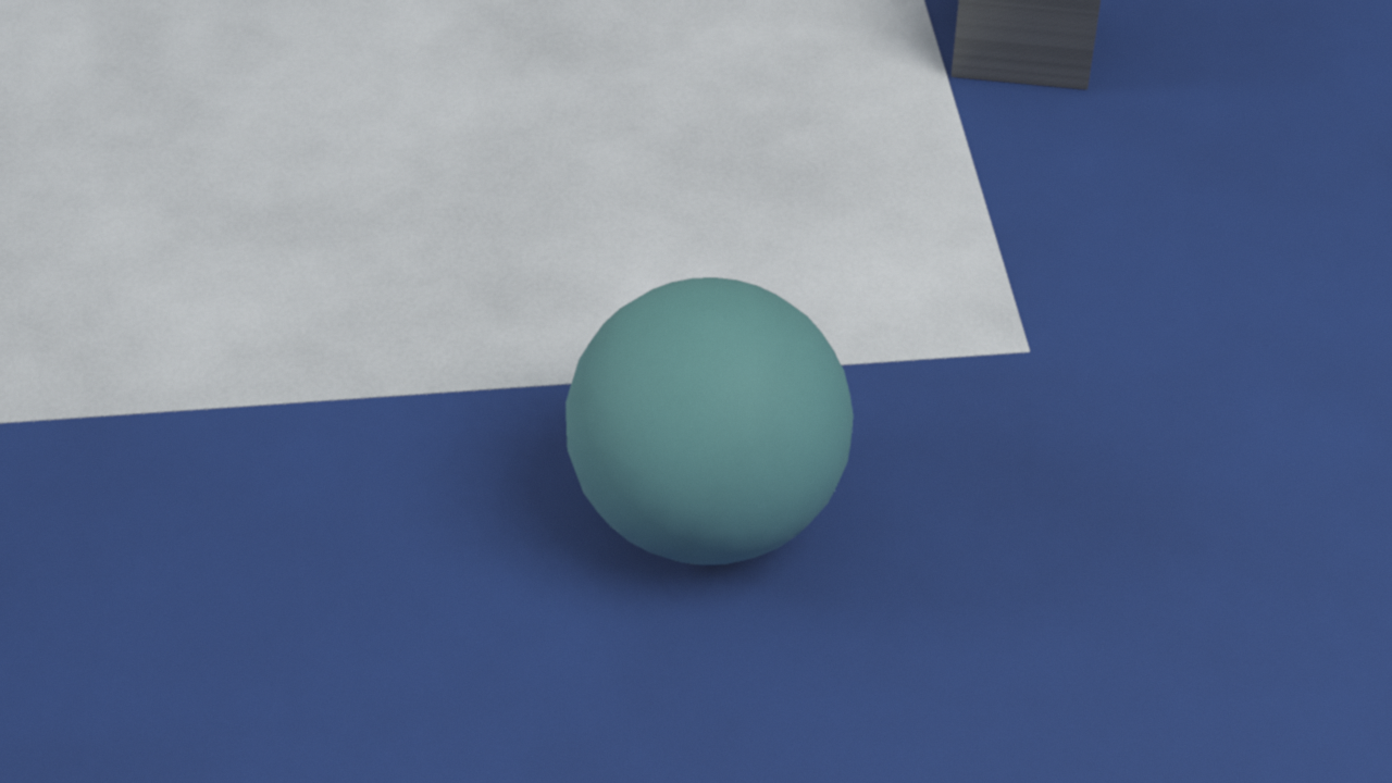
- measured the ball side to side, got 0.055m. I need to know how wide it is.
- 0.055m
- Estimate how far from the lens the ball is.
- The camera is 0.488m from the ball.
